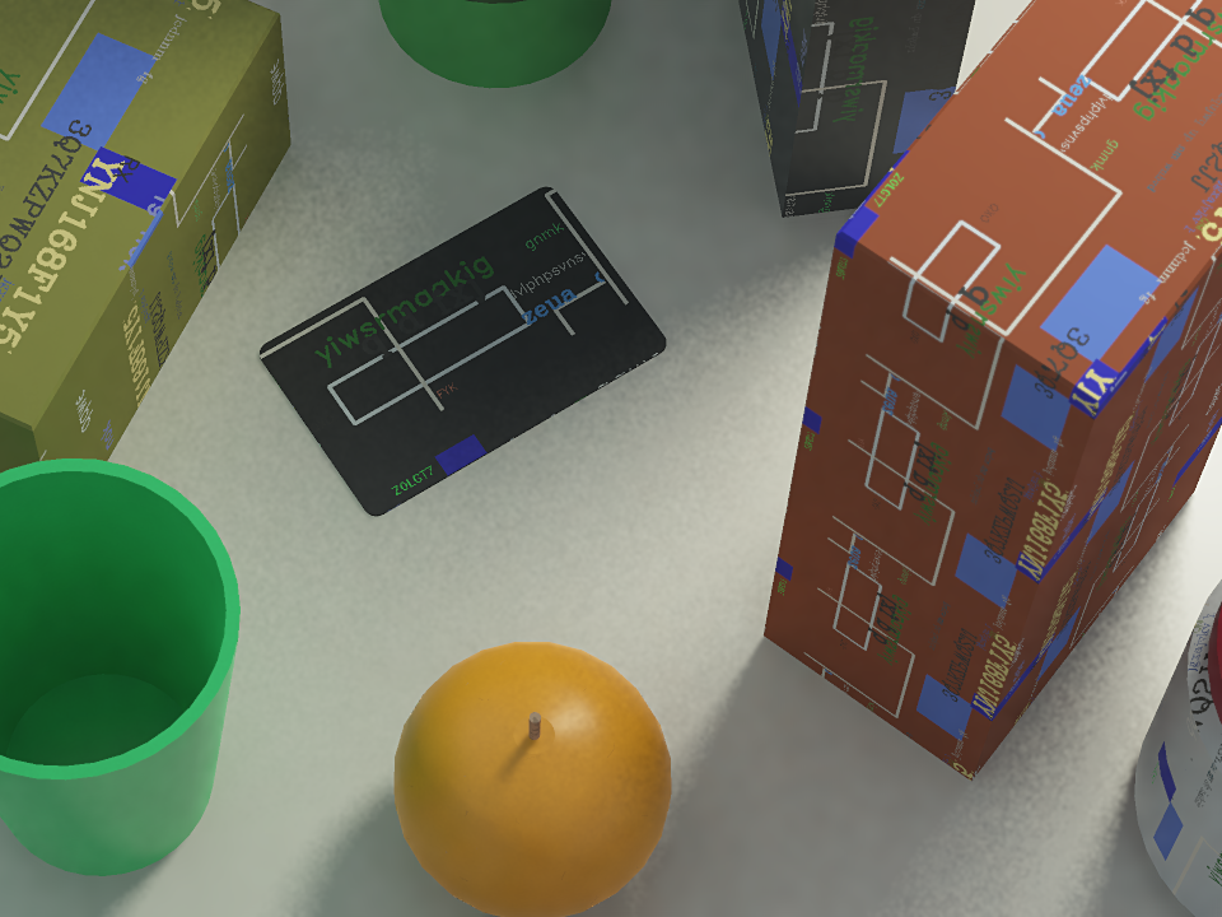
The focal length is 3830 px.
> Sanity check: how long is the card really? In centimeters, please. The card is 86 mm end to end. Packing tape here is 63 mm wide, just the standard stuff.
8.6 cm
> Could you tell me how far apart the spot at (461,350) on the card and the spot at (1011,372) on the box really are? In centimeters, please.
around 23.8 cm
